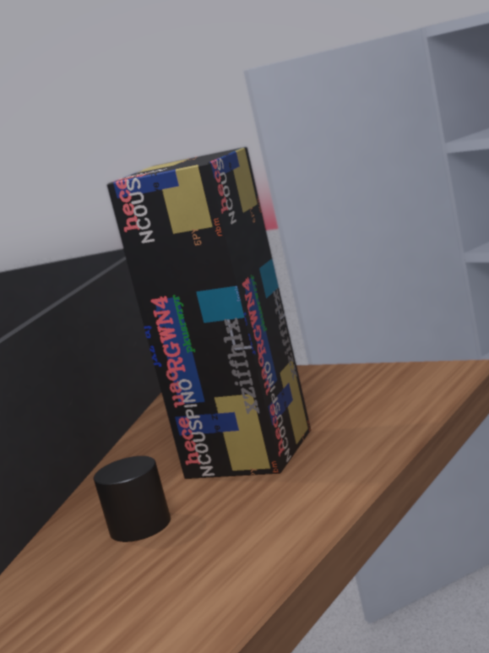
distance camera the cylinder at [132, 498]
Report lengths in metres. 0.56 meters
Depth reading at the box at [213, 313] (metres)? 0.594 meters
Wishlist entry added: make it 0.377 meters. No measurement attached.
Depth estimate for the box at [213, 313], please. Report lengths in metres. 0.594 meters
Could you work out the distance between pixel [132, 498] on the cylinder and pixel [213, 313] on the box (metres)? 0.122 meters
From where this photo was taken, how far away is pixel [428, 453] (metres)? 0.614 meters
